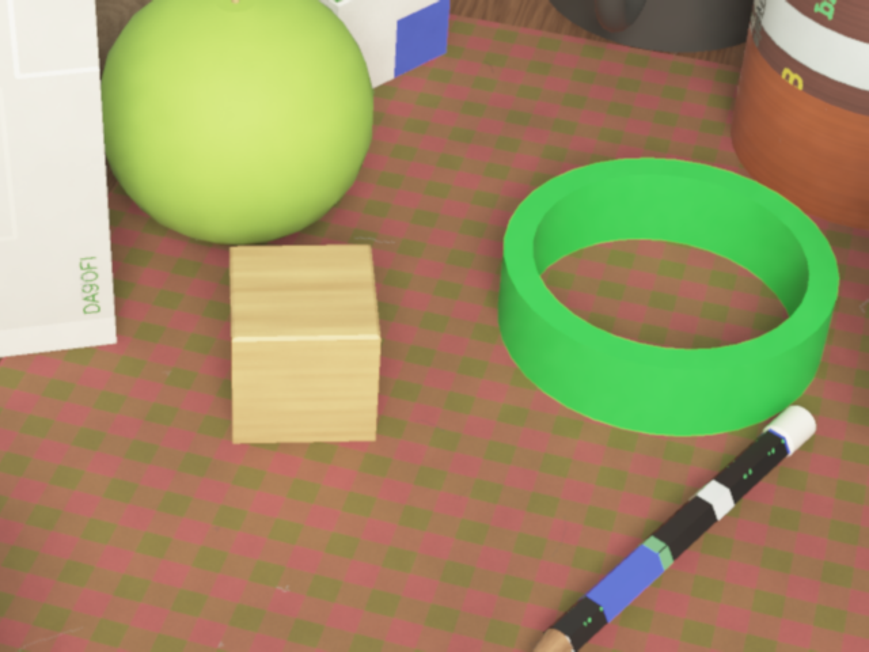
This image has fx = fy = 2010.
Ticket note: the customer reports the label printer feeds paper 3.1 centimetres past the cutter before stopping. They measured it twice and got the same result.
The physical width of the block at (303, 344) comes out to 3.8 centimetres.
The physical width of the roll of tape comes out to 8.8 centimetres.
